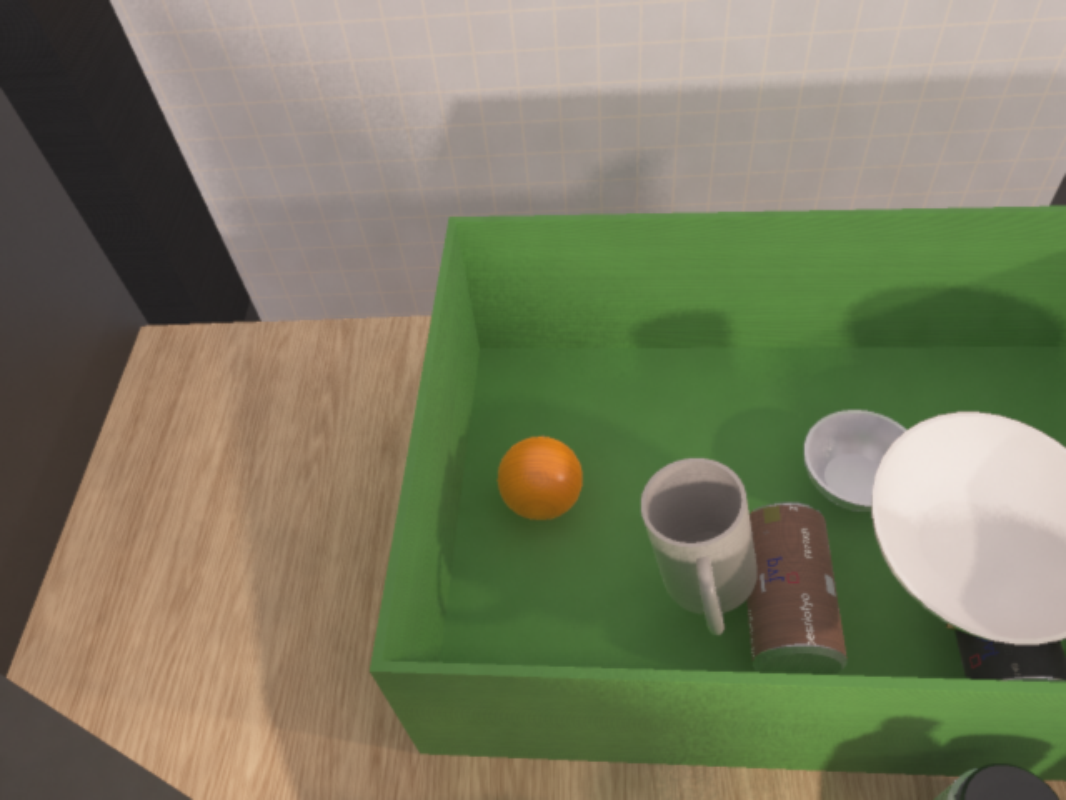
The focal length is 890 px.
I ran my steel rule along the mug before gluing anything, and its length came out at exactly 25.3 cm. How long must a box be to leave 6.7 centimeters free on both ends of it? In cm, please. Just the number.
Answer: 38.7
